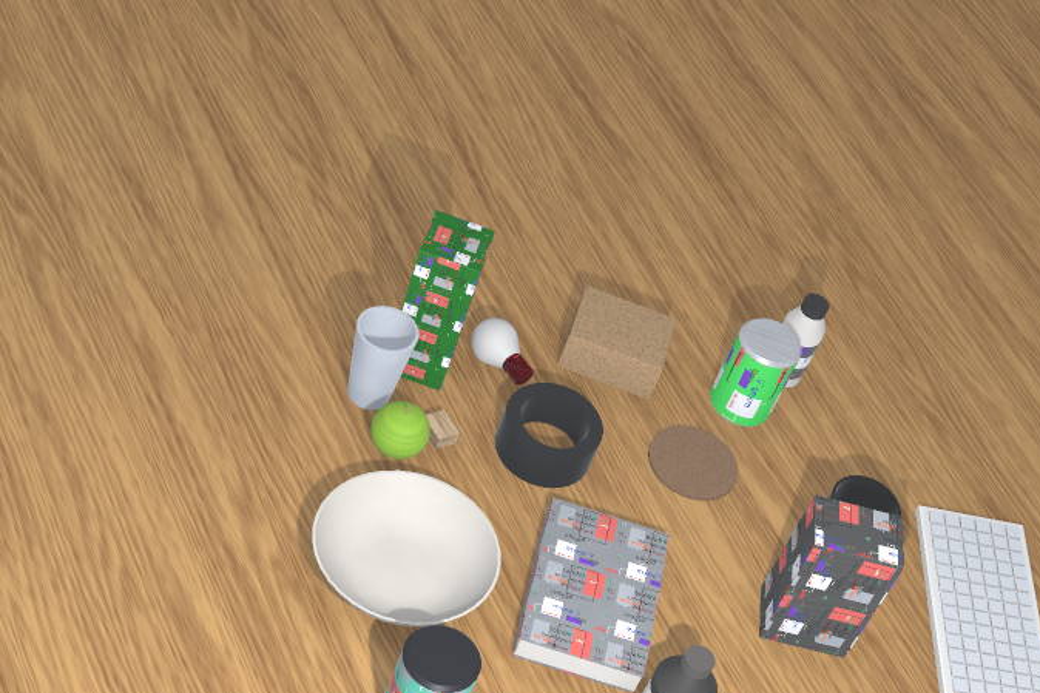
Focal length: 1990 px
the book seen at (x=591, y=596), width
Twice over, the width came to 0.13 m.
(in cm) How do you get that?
True span ~ 13.0 cm (given)
No estimate is needed, so the answer is 13.0 cm.
